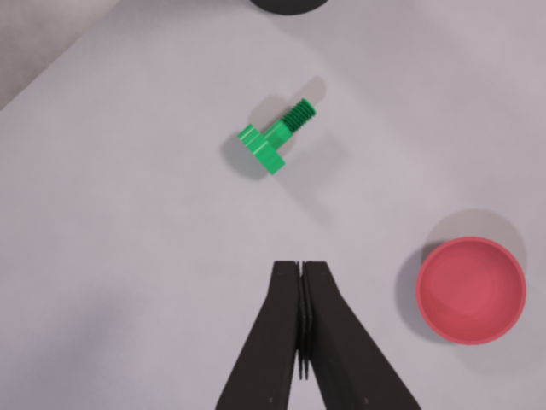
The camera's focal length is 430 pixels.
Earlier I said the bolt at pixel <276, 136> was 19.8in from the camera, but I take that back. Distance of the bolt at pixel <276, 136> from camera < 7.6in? no
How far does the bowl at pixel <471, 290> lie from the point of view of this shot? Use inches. 12.6in
